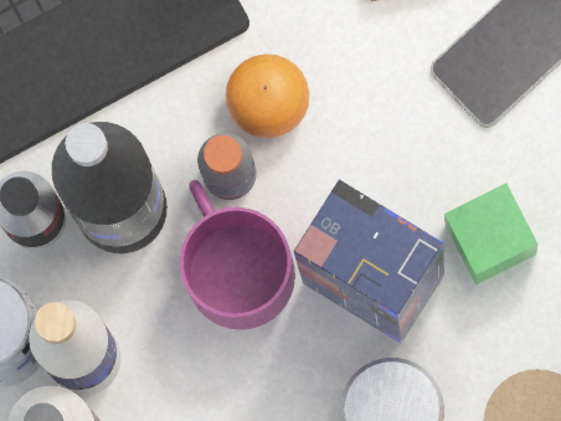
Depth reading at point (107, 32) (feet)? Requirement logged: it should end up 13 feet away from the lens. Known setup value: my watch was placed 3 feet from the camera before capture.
10.2 feet
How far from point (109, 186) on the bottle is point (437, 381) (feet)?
1.2 feet
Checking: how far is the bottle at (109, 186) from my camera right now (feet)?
9.4 feet
